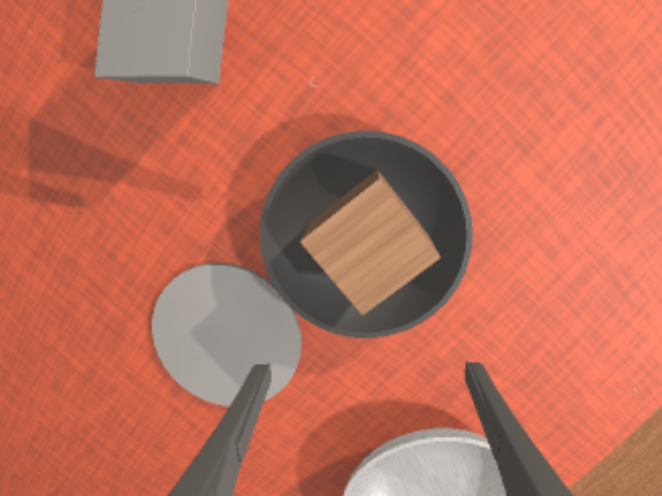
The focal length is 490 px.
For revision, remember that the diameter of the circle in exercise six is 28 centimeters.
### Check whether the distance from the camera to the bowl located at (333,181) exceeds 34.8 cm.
no

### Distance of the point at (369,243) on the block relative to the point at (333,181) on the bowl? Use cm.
5.1 cm

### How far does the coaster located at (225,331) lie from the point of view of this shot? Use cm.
26.8 cm

